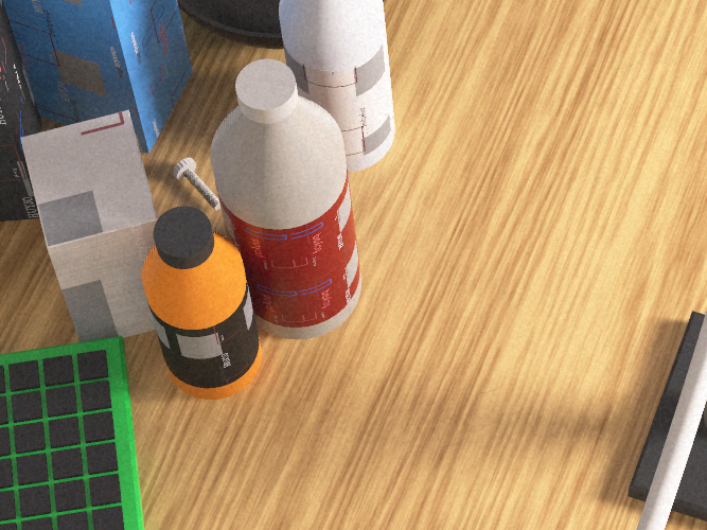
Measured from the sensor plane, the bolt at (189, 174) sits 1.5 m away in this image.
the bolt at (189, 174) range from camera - 1.5 m.
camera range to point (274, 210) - 1.3 m.
